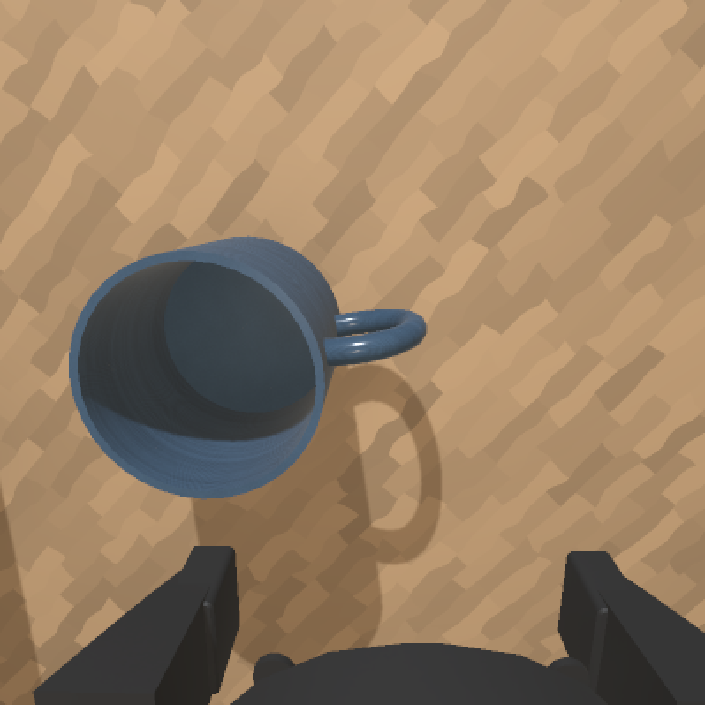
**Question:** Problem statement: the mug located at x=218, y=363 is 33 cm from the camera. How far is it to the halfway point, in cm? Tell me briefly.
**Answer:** That would be 16.5 cm.

